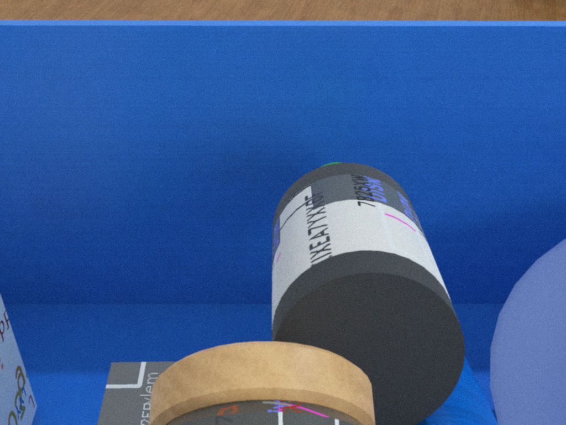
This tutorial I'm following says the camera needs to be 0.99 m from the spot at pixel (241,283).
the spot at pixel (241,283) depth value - 0.46 m
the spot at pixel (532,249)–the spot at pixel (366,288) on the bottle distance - 0.232 m
